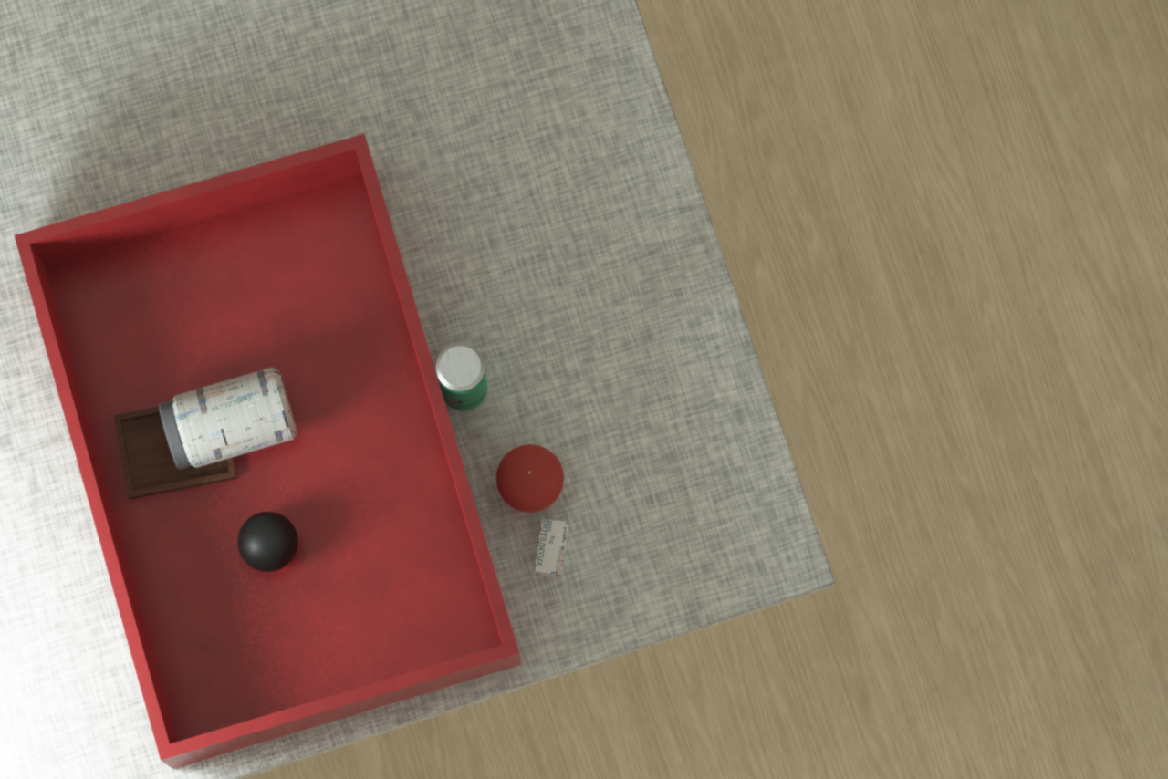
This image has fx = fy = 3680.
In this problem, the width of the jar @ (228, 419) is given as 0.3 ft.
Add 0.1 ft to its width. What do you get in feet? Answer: 0.4 ft.
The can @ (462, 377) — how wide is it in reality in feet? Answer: 0.2 ft.
